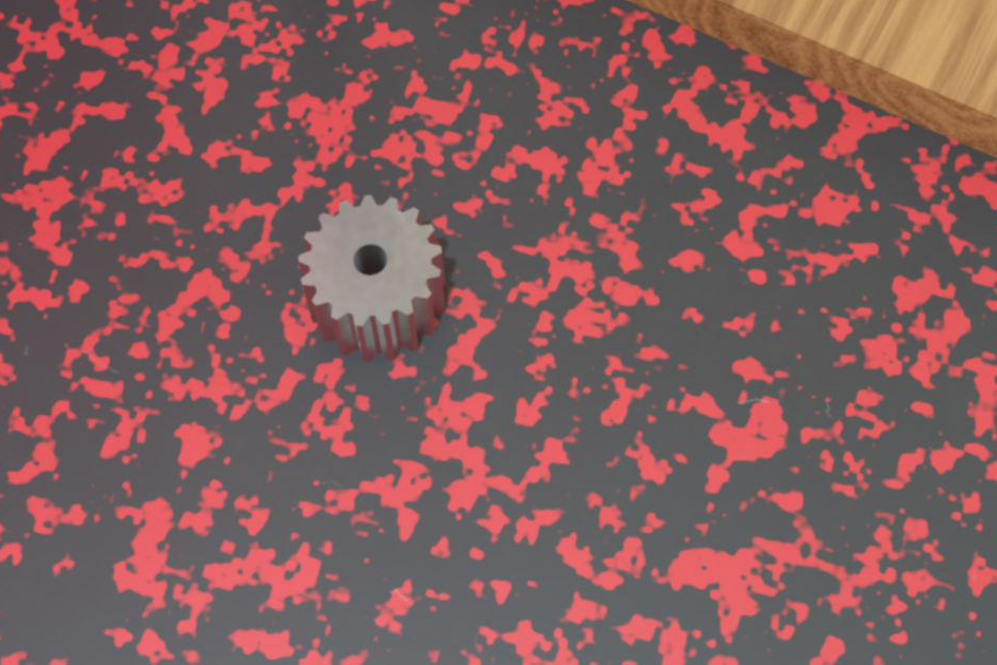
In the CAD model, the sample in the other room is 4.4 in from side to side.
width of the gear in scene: 1.1 in
